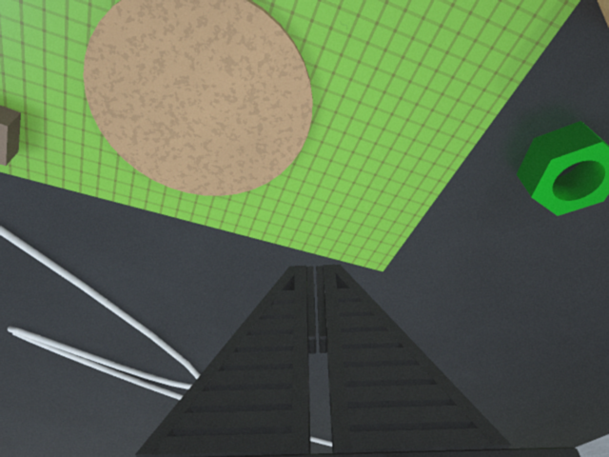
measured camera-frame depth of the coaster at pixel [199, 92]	20 centimetres
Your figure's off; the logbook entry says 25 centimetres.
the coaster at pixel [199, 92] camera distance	25 centimetres
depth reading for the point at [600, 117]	27 centimetres
